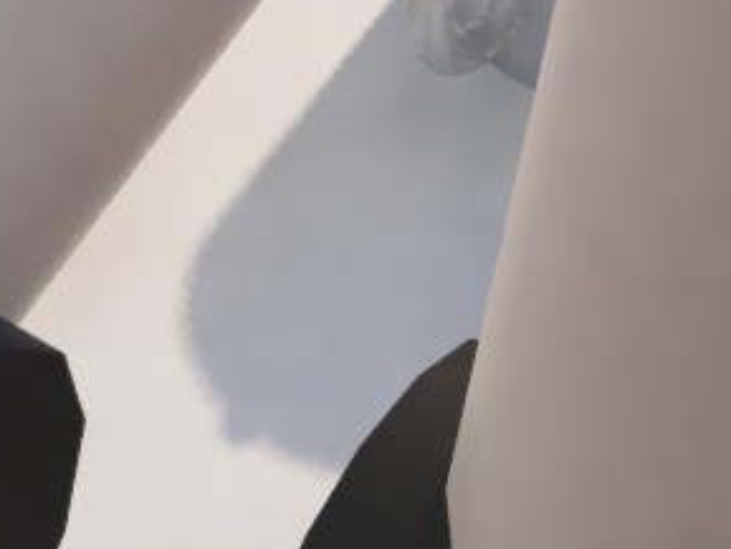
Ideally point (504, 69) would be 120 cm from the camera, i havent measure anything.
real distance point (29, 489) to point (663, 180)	37.6 cm.
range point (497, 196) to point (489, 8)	4.4 cm.
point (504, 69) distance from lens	168.3 cm.
